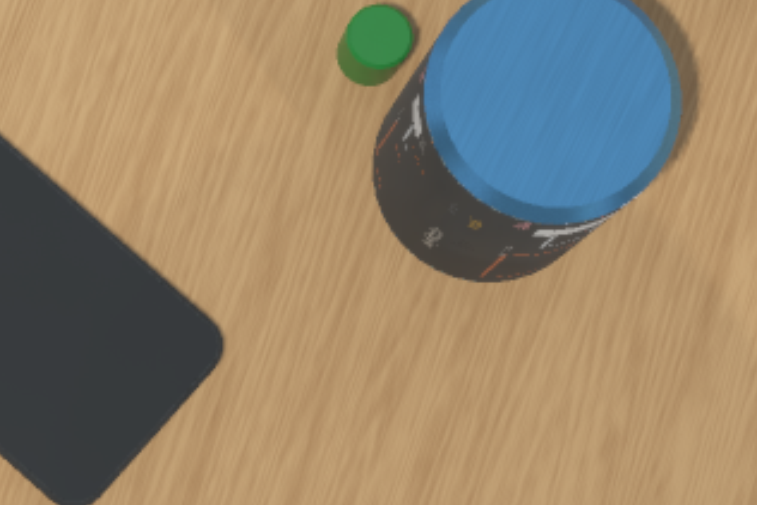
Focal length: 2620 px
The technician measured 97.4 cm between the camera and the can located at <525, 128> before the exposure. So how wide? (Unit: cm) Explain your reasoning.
Depth ≈ 97.4 cm (your figure)
Endpoints: (435, 41), (609, 215)
Apparent size = √((609 − 435)² + (215 − 41)²) = 246 px
Real size = depth × apparent size / focal length = 97.4 × 246 / 2620 = 9.1 cm
